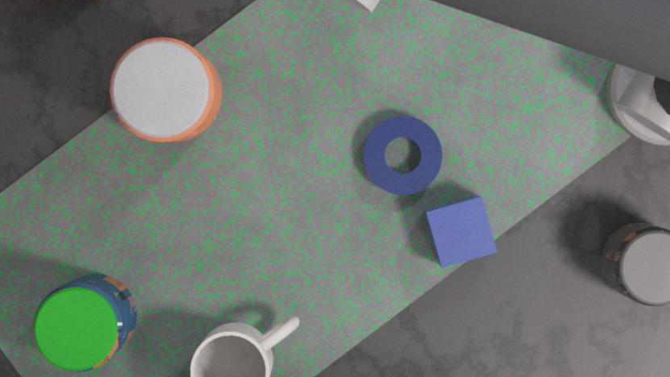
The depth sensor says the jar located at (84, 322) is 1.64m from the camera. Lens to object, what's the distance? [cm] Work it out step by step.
Distance ≈ 164.0 cm (as stated)
Answer: 164.0 cm
